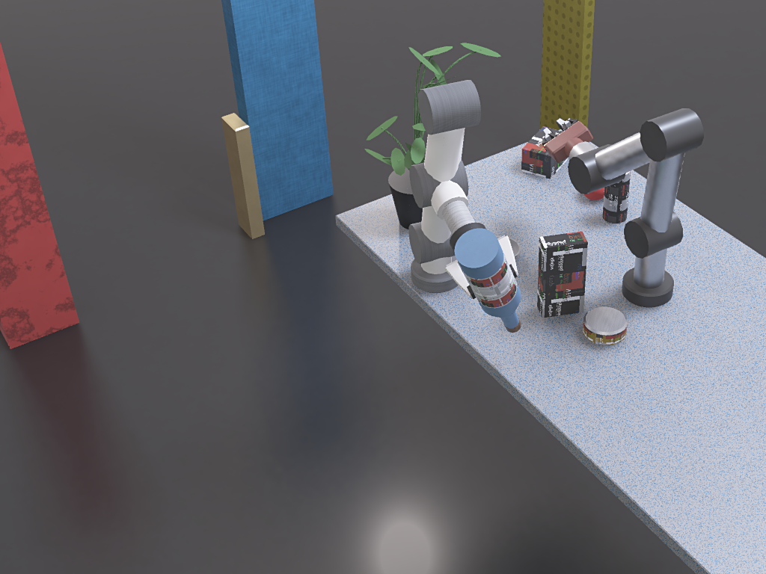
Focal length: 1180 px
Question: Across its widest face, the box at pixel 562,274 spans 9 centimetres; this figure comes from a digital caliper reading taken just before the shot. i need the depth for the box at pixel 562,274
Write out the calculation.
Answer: True span ≈ 9.0 cm (given)
Edges: (538, 273), (585, 275)
Span in pixels = √((585 - 538)² + (275 - 273)²) = 47 px
Distance from the camera = focal length · true span / span in pixels = 1180 · 9.0 / 47 = 226.0 cm
